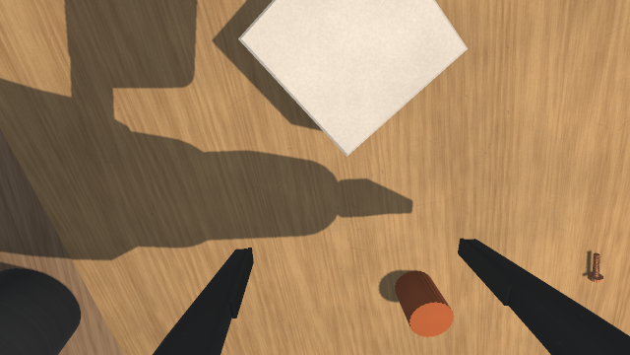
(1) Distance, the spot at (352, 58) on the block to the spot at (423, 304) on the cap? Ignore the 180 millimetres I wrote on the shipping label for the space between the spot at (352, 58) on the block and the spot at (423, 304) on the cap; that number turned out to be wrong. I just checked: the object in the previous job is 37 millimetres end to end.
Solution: About 129 millimetres.
